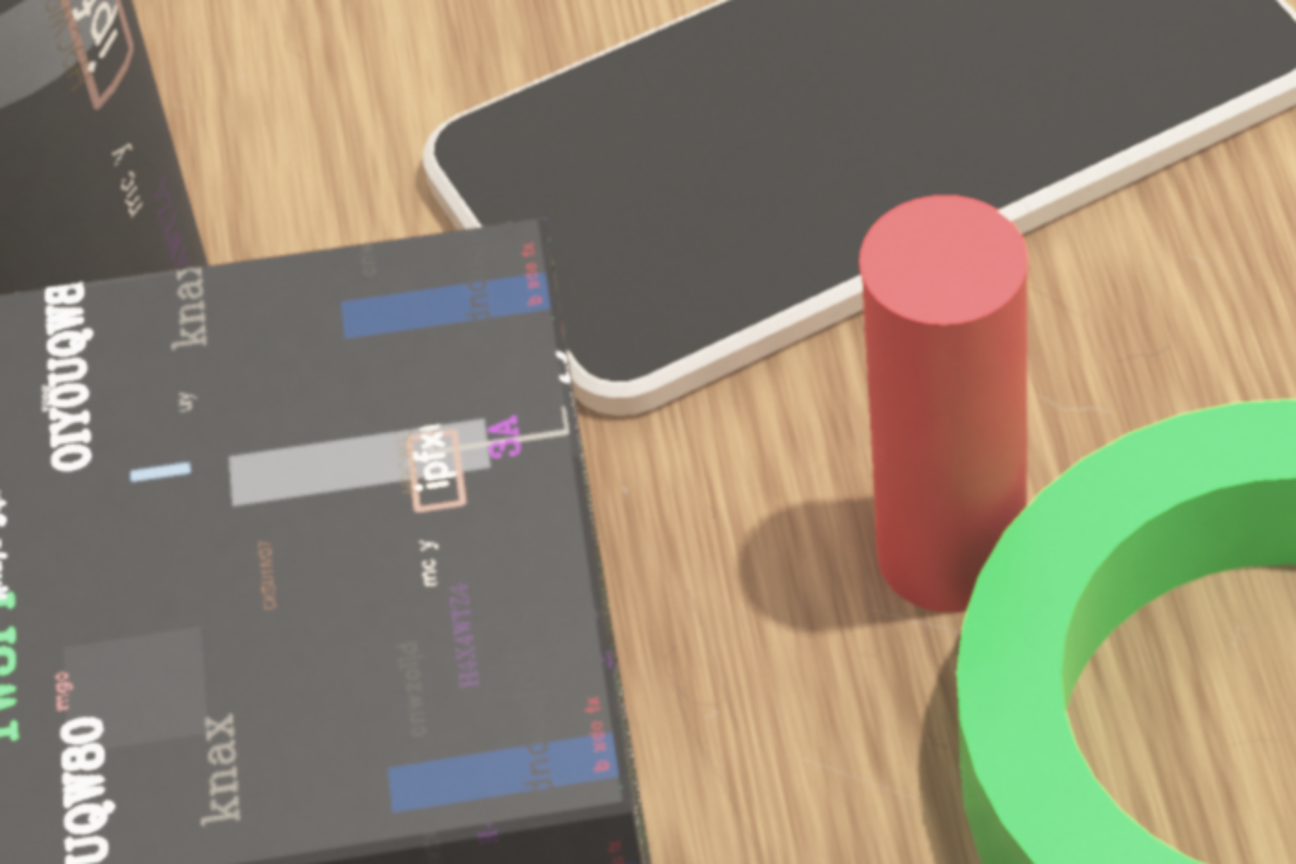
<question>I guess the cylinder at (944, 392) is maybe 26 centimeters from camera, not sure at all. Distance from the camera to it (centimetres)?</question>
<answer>about 53.1 cm</answer>
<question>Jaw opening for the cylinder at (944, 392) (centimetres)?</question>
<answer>about 2.4 cm</answer>
